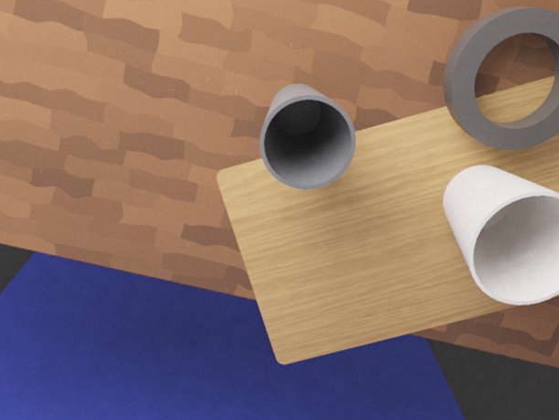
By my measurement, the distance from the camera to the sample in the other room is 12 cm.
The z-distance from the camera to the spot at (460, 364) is 140 cm.
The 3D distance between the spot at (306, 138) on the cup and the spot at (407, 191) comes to 11 cm.
